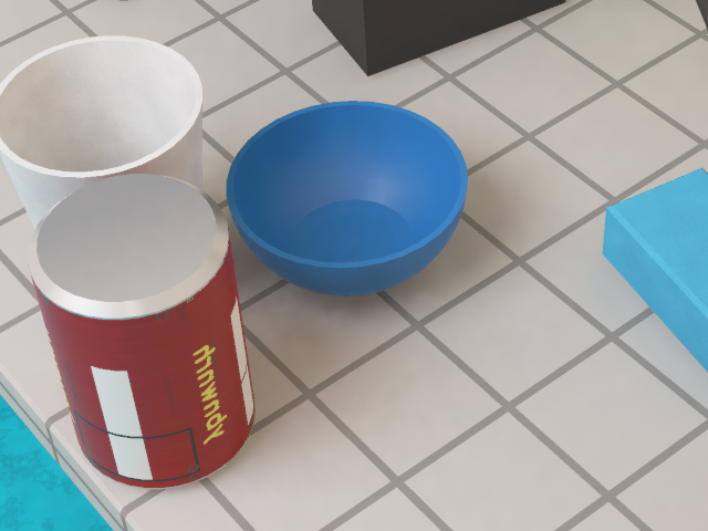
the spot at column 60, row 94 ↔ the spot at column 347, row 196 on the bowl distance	14.2 centimetres
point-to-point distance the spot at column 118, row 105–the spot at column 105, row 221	11.7 centimetres
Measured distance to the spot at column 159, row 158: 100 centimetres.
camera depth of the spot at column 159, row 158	100 centimetres
